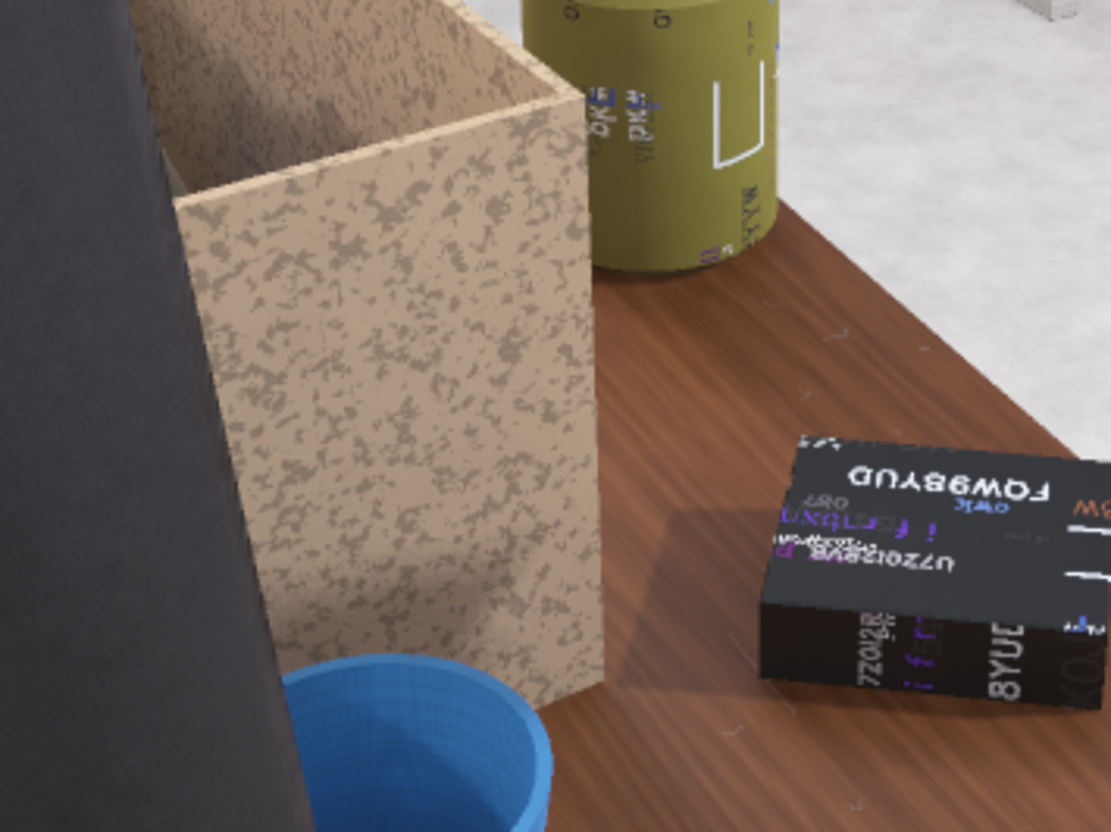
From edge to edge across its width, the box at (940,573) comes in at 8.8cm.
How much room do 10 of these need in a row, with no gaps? 88cm.
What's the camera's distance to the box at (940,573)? 60.9cm.
